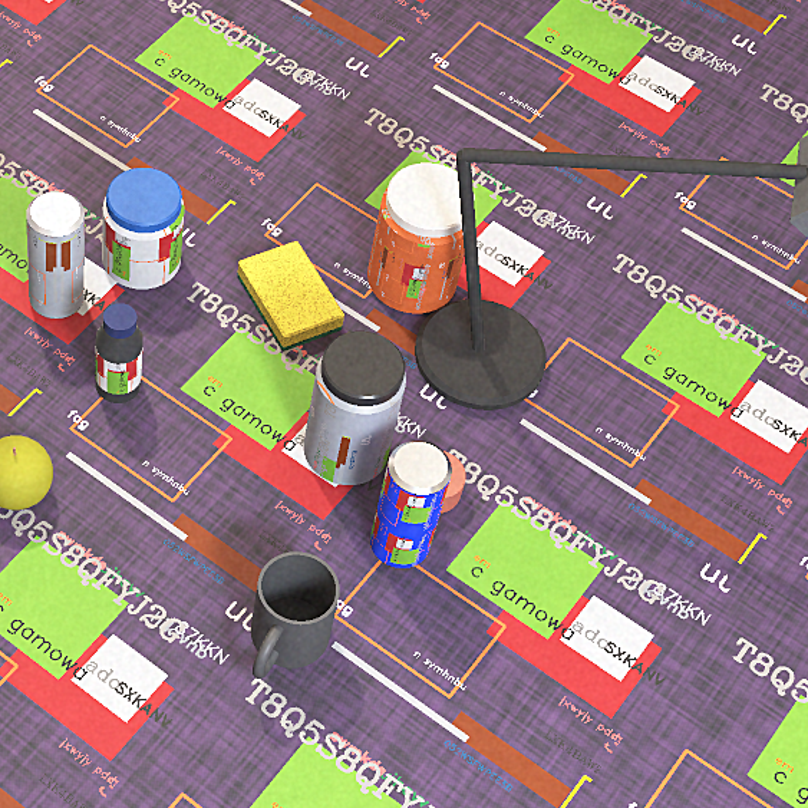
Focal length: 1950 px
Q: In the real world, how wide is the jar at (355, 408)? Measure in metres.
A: Close to 0.08 m.
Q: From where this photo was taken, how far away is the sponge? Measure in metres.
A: Estimated at 1.86 m.
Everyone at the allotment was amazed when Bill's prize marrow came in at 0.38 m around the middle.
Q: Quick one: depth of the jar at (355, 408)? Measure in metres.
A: Somewhere near 1.66 m.
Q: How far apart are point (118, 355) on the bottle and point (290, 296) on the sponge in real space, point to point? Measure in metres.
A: About 0.2 m.
